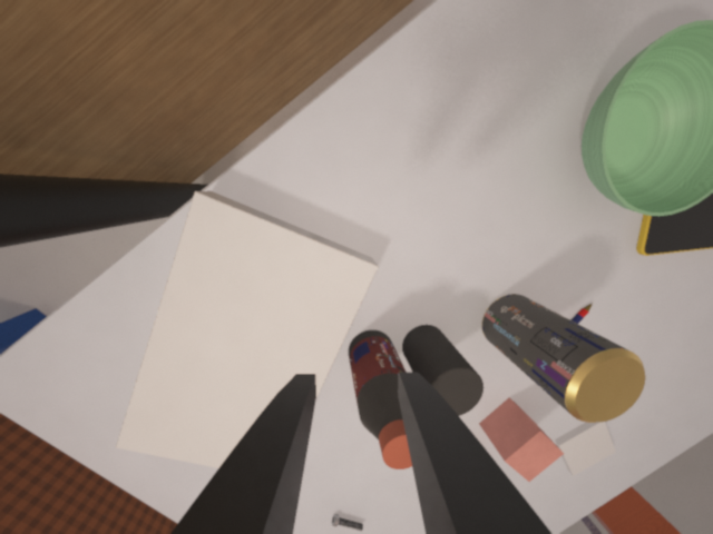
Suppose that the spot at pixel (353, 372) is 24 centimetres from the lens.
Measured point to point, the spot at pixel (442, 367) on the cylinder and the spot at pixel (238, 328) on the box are 17 centimetres apart.
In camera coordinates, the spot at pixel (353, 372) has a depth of 24 centimetres.
